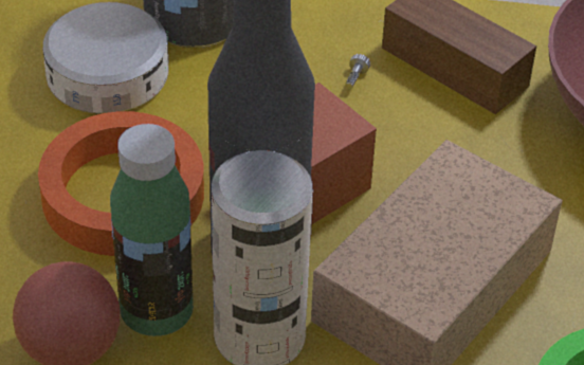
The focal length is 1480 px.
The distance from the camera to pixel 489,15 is 43 in.
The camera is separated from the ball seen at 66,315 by 32 in.
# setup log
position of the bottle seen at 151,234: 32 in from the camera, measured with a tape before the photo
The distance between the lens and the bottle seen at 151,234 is 32 in.
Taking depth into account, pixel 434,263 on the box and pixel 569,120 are 8 in apart.
